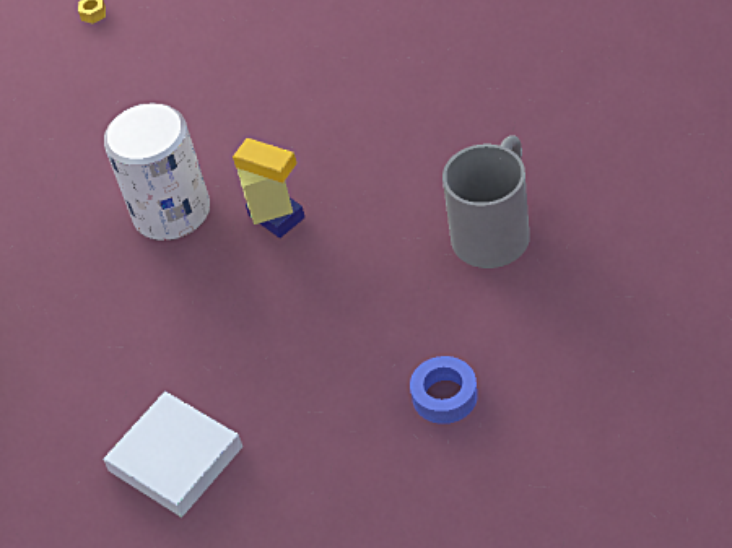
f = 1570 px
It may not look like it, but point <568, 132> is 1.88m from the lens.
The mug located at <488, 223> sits 1.71m from the camera.
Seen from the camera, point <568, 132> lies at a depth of 1.88m.
